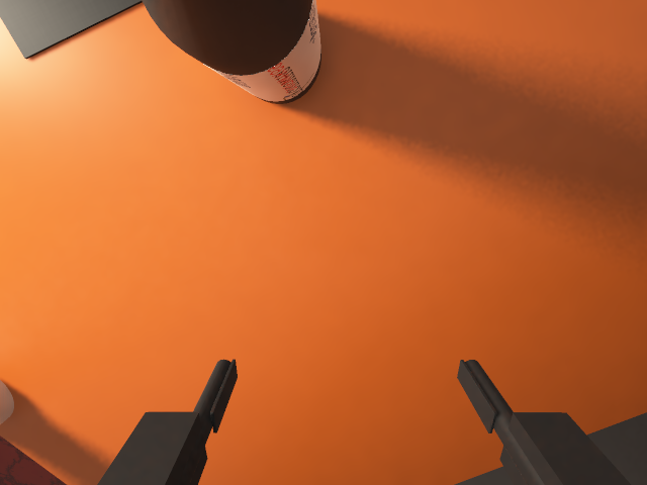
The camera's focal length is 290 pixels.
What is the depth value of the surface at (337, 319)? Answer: ~10.9 inches.
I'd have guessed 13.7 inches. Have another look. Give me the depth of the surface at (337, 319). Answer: ~10.9 inches.
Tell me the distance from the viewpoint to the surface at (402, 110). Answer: ~8.5 inches.
